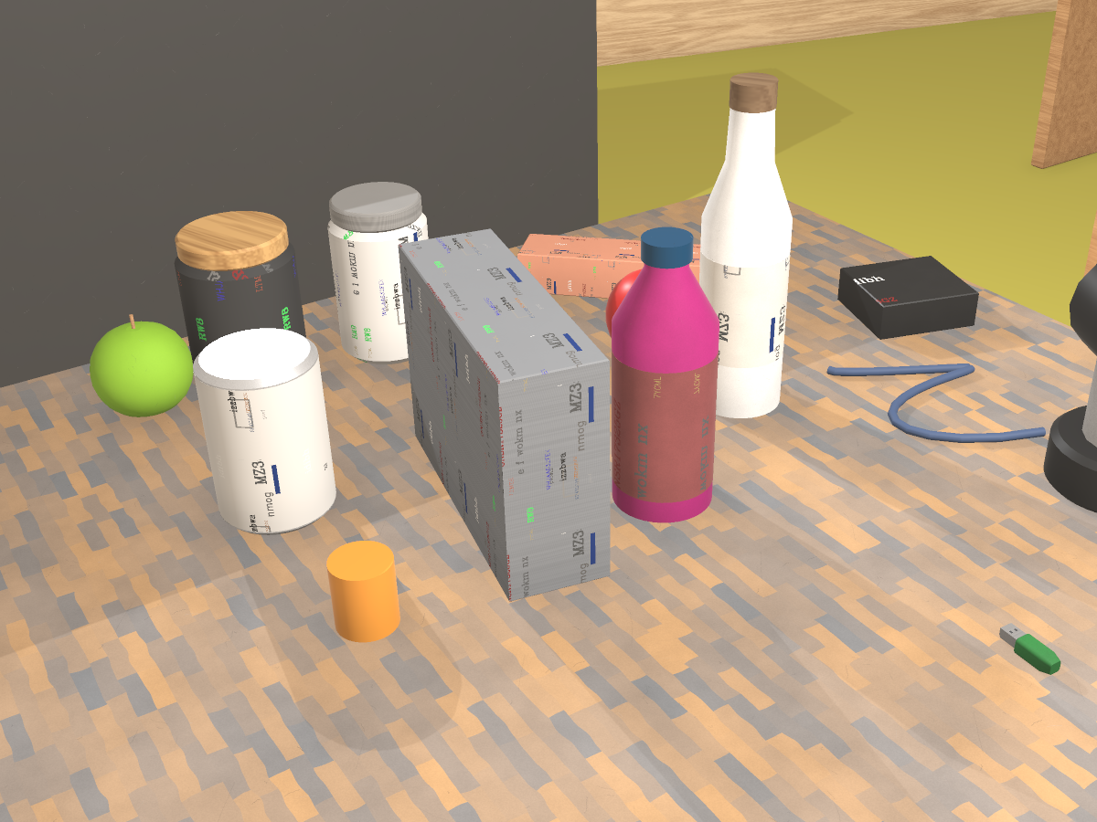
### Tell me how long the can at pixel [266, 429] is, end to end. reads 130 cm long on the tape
130 cm can't be right. It looks like about 126mm.

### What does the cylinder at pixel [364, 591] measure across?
about 35mm

